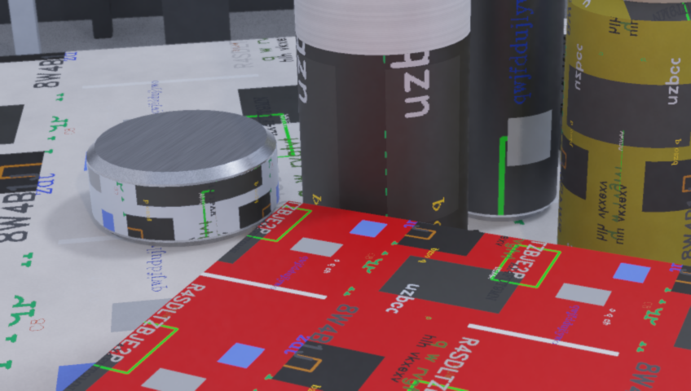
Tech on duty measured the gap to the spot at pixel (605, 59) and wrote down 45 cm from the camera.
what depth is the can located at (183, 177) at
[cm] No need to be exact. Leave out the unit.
55

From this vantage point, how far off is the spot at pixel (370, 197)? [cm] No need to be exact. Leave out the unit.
44

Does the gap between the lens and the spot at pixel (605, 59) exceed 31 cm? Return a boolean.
True

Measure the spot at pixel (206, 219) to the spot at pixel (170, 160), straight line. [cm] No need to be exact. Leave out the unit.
3

